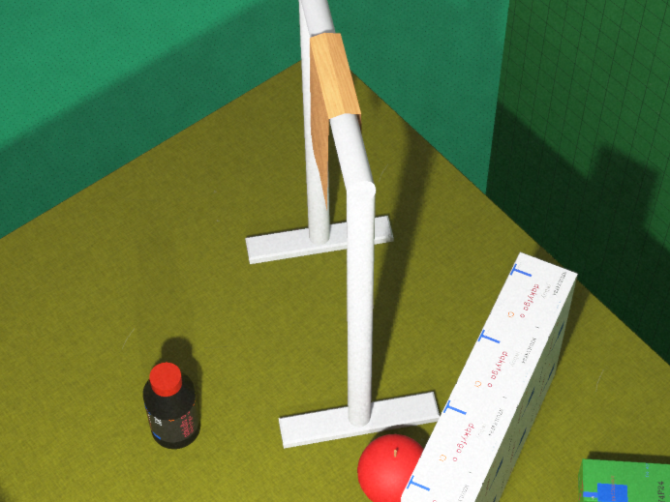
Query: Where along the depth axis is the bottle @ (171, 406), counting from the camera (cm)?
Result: ~140 centimeters
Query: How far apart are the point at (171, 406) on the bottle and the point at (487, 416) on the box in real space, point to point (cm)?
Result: ~32 centimeters
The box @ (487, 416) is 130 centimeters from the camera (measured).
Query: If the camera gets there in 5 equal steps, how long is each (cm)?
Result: 26 centimeters
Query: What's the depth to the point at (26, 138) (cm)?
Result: ~267 centimeters
